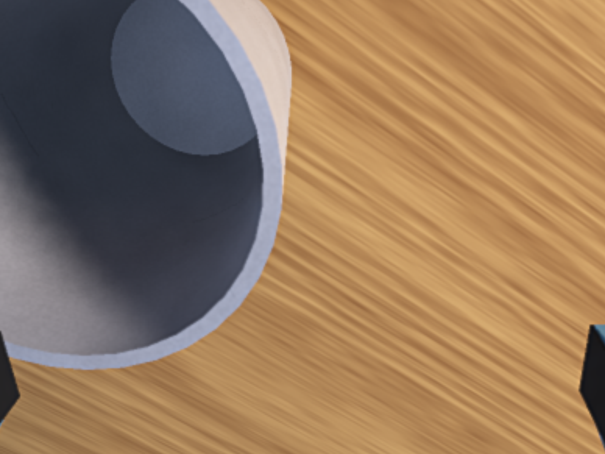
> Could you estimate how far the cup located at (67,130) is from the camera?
173 millimetres
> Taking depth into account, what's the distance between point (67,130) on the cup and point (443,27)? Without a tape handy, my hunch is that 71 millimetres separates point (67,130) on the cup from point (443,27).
102 millimetres
